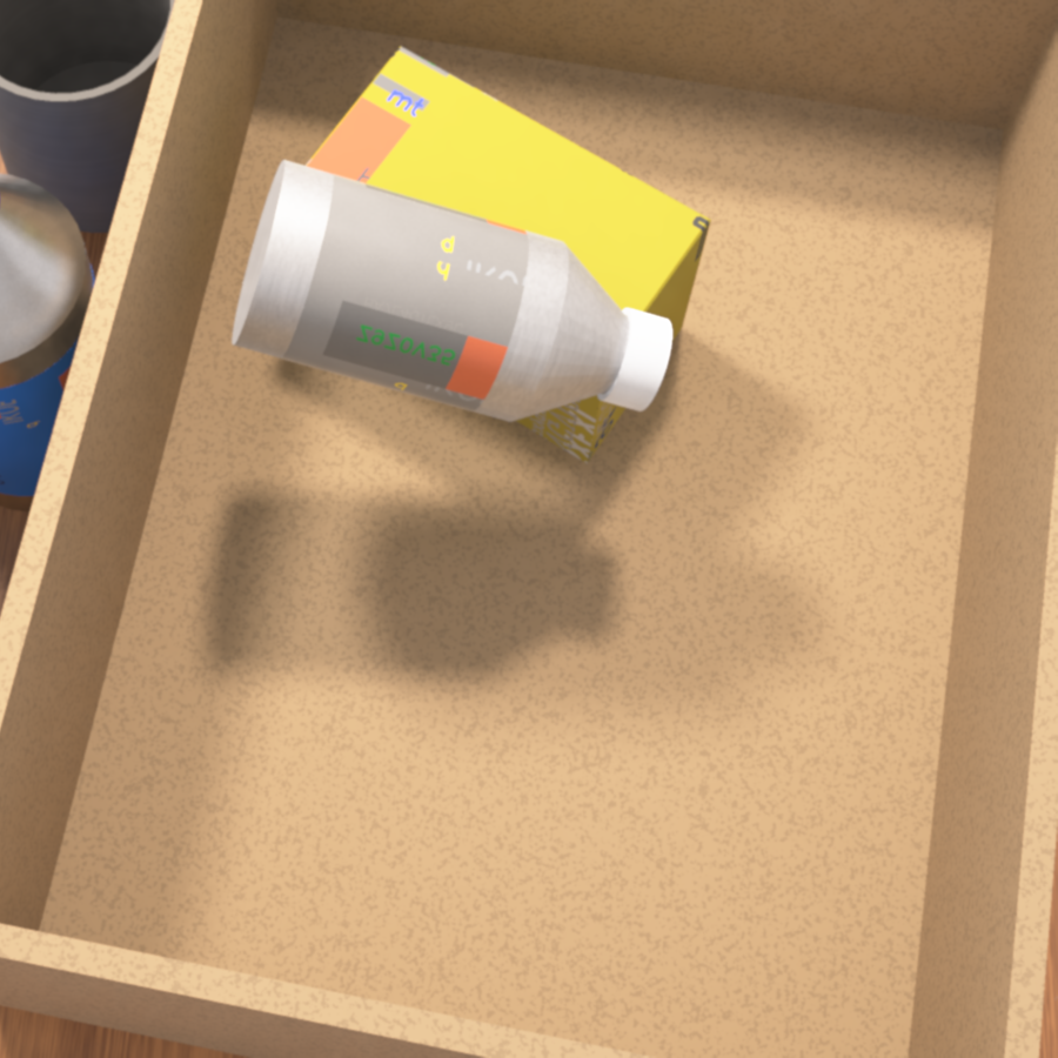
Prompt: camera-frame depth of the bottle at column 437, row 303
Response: 59.2cm

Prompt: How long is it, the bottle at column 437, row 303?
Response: 13.1cm

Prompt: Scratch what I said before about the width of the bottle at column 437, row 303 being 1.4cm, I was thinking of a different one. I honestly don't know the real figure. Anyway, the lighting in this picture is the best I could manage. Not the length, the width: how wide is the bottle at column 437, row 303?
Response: 5.7cm

